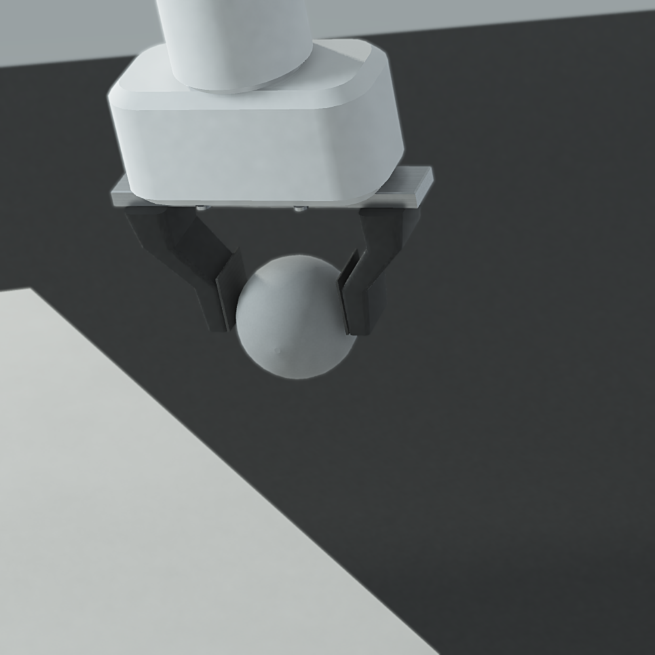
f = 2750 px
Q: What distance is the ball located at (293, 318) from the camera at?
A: 0.9 meters
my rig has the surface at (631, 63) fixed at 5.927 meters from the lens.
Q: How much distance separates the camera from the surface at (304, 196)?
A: 0.866 meters
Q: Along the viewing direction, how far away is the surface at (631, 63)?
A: 5.927 meters
